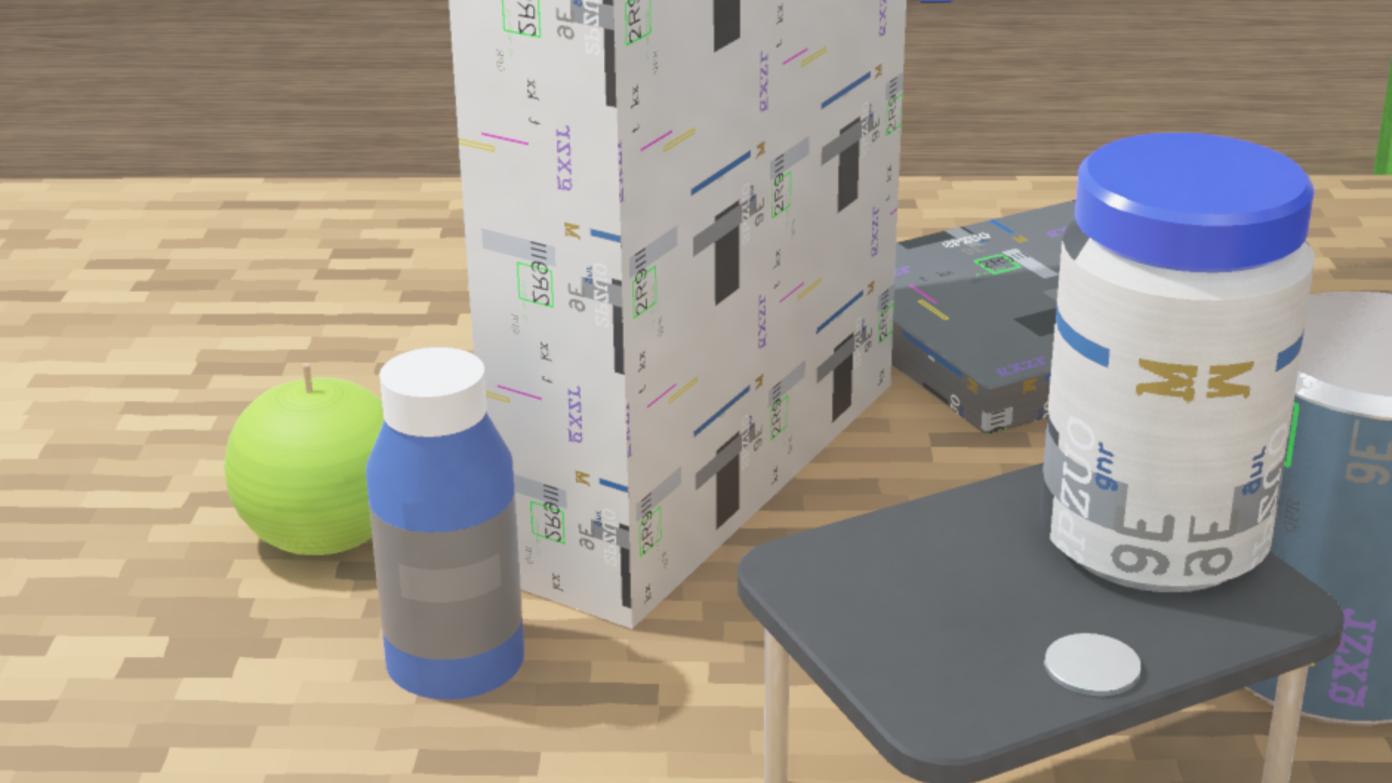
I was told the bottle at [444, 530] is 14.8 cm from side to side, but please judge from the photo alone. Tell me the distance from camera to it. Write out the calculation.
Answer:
Actual span ~ 4.2 cm
Opposite edges: (373, 530), (516, 517)
Span in pixels = sqrt((516 - 373)**2 + (530 - 517)**2) = 144 px
Focal length ~ 1970 px
Depth = focal length * actual span / span in pixels = 1970 * 4.2 / 144 = 57.5 cm
